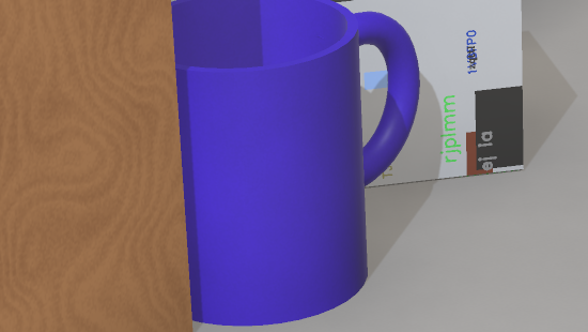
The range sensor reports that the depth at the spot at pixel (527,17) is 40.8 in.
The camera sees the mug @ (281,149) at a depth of 31.2 in.
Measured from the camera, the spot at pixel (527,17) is 40.8 in away.
